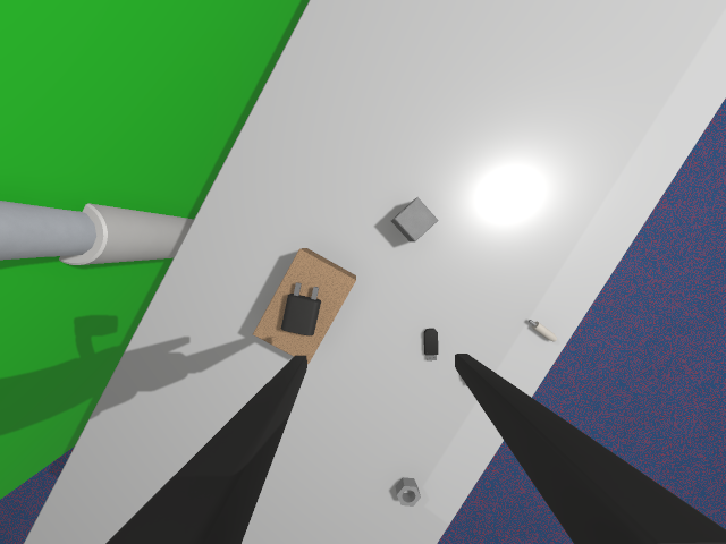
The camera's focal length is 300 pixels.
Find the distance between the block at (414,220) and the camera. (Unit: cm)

~39.1cm

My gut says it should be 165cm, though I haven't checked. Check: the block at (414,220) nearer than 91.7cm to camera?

Yes

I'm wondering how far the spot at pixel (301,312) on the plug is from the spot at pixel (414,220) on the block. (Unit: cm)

~18.6cm

